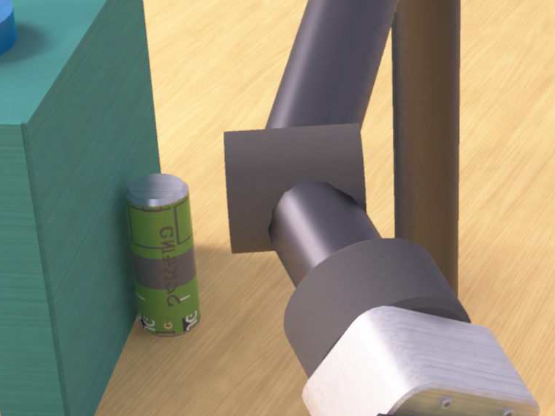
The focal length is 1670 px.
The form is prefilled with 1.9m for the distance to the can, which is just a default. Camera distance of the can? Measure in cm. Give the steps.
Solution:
True span ≈ 5.2 cm
Endpoints: (132, 258), (194, 252)
Span in pixels = √((194 - 132)² + (258 - 252)²) = 62 px
Depth = focal length · true span / span in pixels = 1670 · 5.2 / 62 = 140.1 cm
